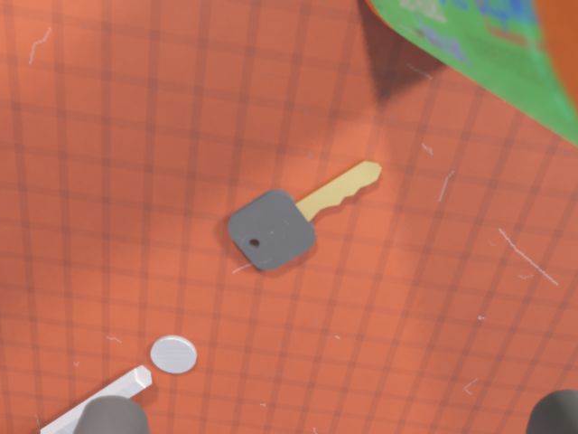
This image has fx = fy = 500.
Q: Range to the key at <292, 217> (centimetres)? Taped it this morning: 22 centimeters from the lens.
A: 22 centimetres
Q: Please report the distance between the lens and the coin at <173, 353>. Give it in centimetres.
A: 25.8 centimetres
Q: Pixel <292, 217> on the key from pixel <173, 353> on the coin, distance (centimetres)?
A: 10.2 centimetres
